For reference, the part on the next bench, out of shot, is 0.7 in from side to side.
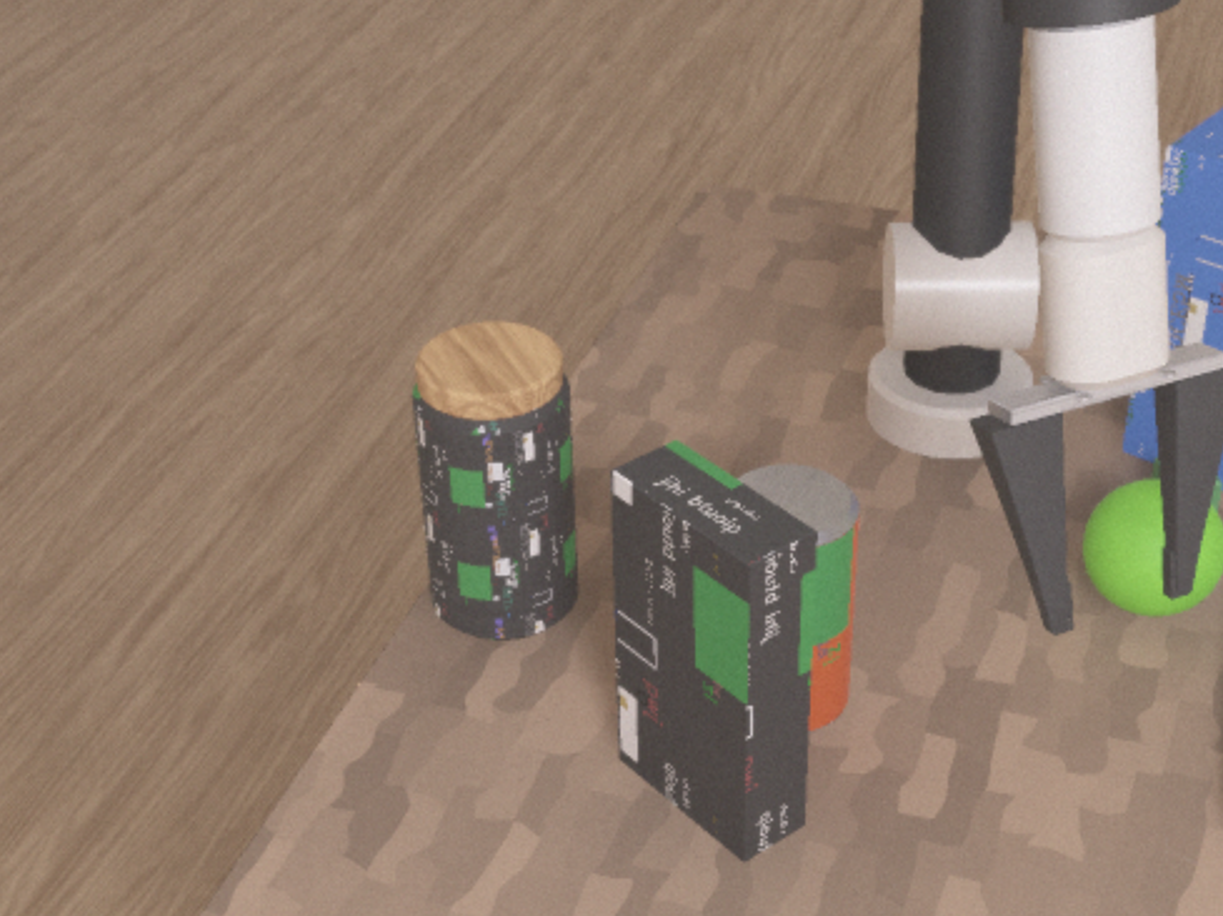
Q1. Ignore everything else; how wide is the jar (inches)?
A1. 2.9 in

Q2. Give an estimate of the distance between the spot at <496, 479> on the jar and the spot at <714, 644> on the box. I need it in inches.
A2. 6.9 in

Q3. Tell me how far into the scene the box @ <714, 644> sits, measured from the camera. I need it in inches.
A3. 35 in

